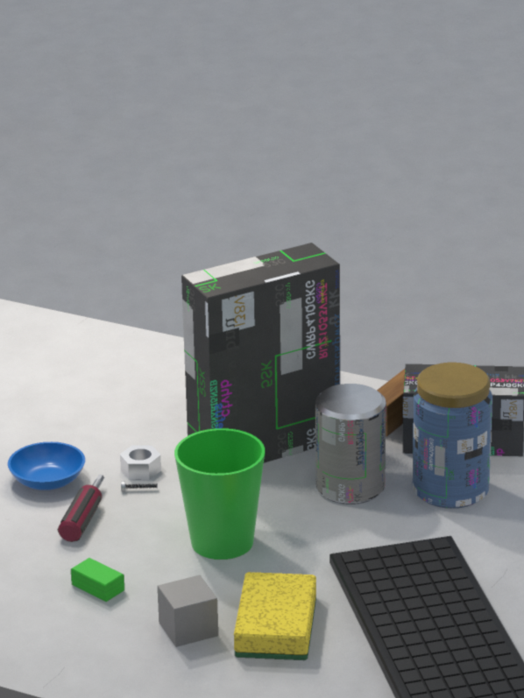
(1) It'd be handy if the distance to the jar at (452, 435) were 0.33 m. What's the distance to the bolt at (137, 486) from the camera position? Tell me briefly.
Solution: Along the camera's viewing axis, the bolt at (137, 486) is 2.57 m out.
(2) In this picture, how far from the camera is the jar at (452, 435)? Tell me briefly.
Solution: The distance between the lens and the jar at (452, 435) is 2.49 m.
